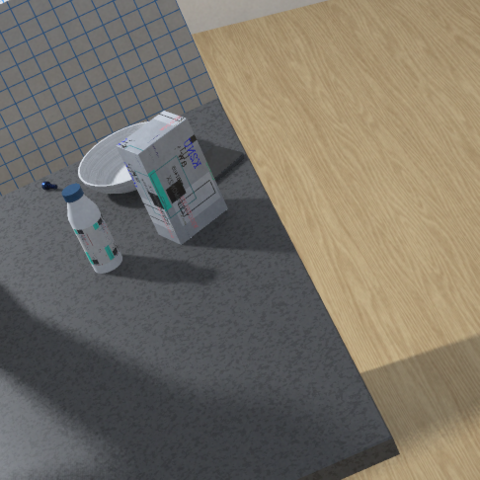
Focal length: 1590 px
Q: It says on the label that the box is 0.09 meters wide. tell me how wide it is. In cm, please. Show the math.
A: True size = 9.0 cm (given)
There's nothing to calculate: the width is 9.0 cm.
